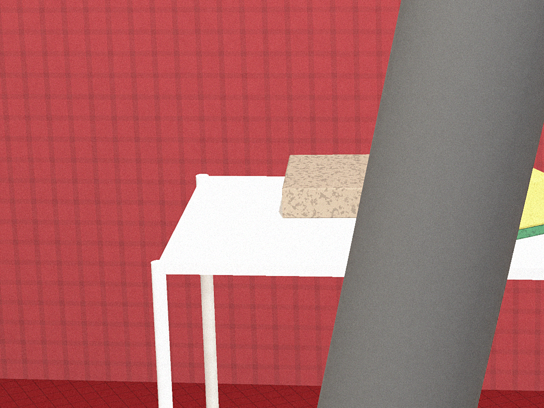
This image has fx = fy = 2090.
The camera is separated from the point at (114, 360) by 138.2 inches.
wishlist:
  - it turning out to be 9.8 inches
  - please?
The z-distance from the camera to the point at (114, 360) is 138.2 inches.
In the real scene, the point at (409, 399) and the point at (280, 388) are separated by 114.1 inches, point to point.
